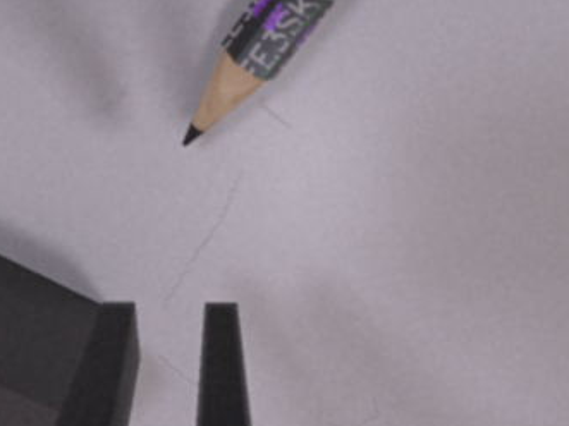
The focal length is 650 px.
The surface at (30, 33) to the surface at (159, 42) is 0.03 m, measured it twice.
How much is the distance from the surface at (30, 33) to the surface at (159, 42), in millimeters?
30
